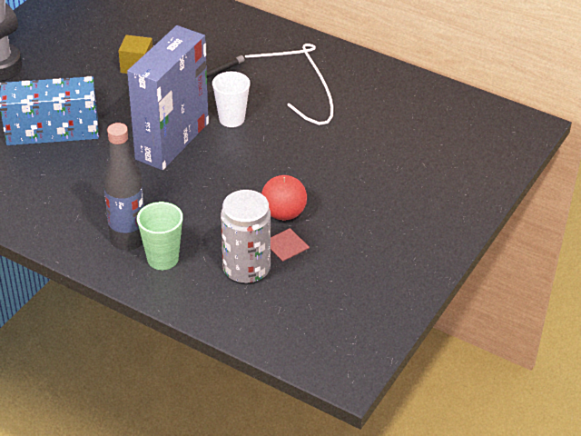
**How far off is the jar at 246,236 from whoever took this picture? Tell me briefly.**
About 2 meters from the camera.

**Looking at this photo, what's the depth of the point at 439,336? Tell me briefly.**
Estimated at 3.02 meters.

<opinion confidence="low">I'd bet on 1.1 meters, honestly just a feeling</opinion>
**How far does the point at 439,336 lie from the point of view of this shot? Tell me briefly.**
About 3.02 meters from the camera.

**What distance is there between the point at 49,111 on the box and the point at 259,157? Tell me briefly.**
Roughly 0.37 meters in a straight line.

